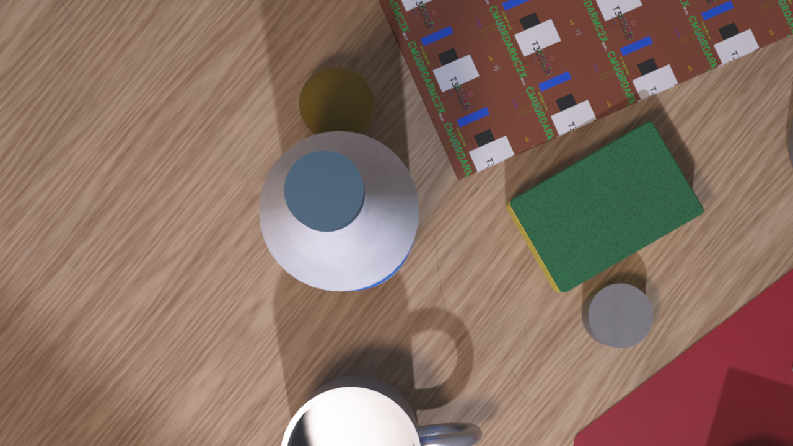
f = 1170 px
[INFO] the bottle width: 74 mm
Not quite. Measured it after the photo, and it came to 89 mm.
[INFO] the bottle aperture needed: 89 mm
